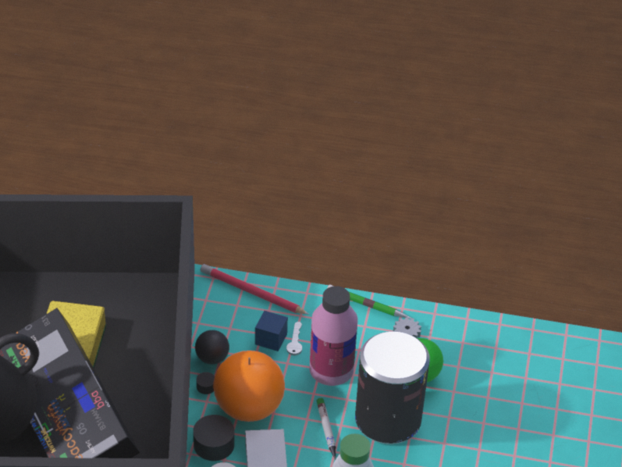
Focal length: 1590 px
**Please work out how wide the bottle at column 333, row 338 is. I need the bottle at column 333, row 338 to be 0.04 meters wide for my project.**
0.05 meters.

